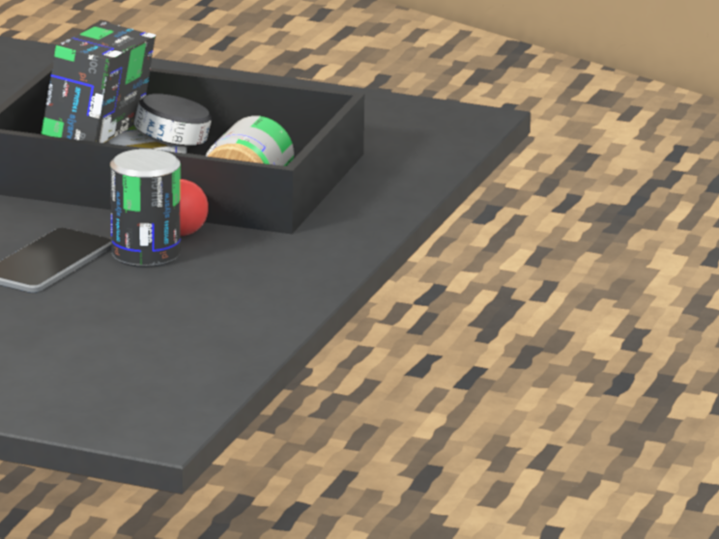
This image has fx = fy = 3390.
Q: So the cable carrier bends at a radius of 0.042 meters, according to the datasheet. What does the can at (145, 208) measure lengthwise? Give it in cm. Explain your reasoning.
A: Distance ≈ 361.5 cm
Edge pixels: (145, 150), (145, 267)
Apparent span = 267 − 150 = 117 px
Actual span = distance × apparent span / focal length = 361.5 × 117 / 3390 = 12.5 cm
